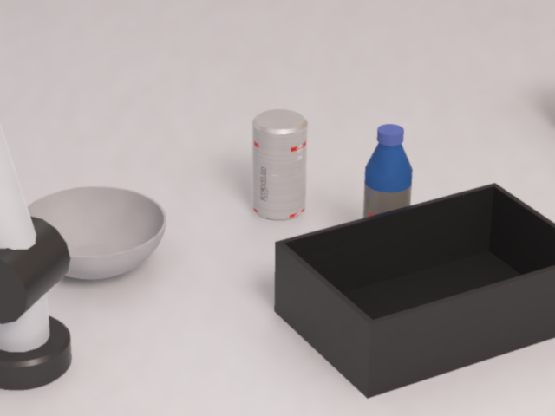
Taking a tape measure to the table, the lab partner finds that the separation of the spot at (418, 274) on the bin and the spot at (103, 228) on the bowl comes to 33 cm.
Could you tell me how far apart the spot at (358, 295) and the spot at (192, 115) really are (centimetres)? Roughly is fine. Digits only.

46

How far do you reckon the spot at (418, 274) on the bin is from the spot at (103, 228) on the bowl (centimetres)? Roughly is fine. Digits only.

33

